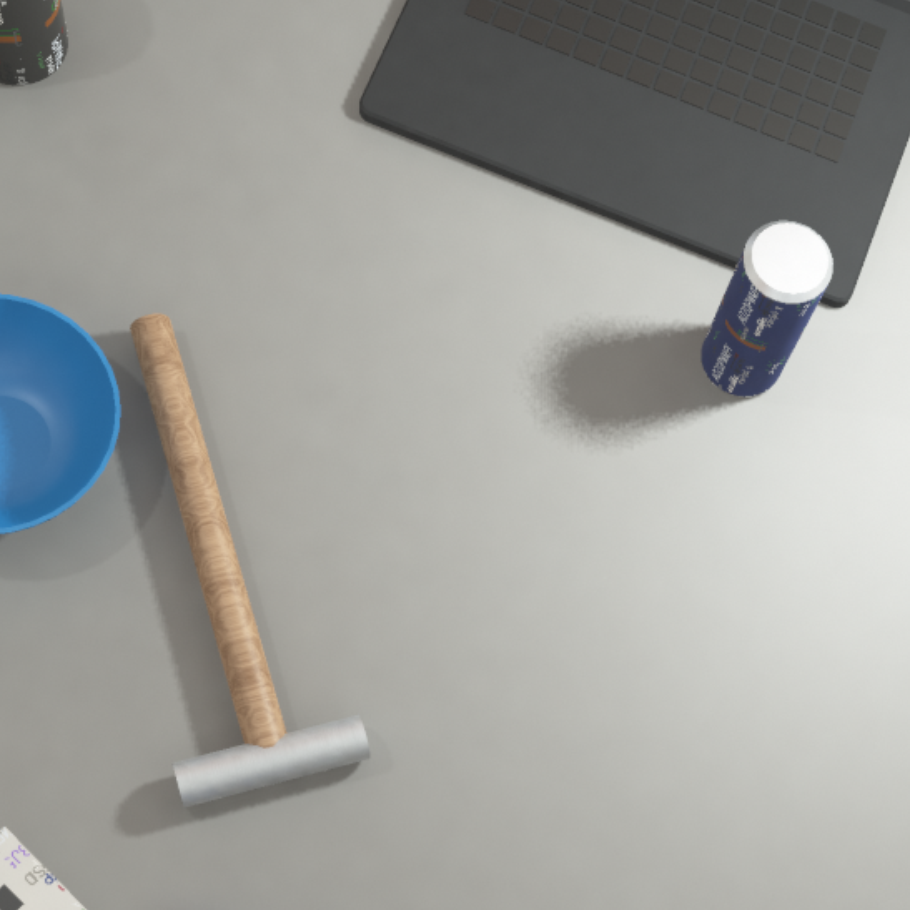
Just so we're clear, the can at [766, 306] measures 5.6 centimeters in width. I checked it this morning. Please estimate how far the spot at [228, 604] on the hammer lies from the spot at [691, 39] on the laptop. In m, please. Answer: 0.562m.
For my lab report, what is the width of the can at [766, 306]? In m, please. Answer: 0.056m.
